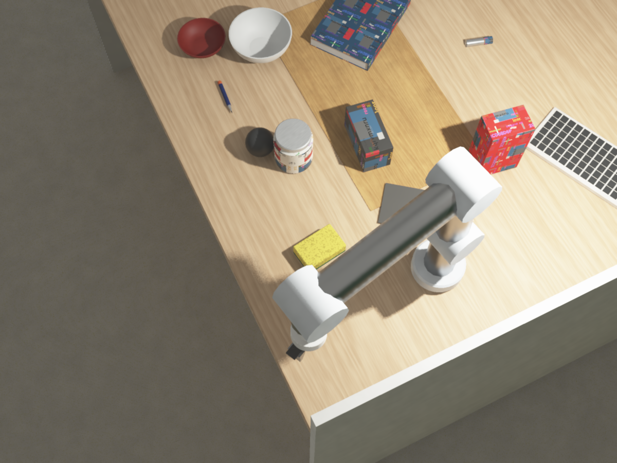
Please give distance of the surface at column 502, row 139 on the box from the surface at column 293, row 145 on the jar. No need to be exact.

0.4 m

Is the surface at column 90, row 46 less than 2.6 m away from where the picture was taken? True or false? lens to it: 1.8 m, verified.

true

